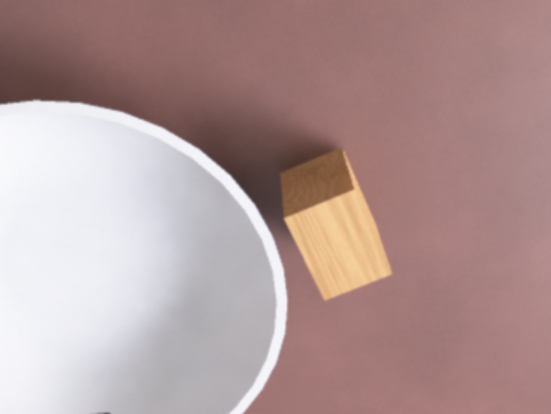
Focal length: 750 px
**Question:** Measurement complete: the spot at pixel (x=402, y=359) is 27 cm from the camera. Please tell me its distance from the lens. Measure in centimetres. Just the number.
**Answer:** 27

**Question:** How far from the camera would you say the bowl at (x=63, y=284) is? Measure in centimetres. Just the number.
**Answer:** 24.7

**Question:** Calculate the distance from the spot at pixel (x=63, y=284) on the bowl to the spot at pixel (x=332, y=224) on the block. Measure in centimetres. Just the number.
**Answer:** 9.6

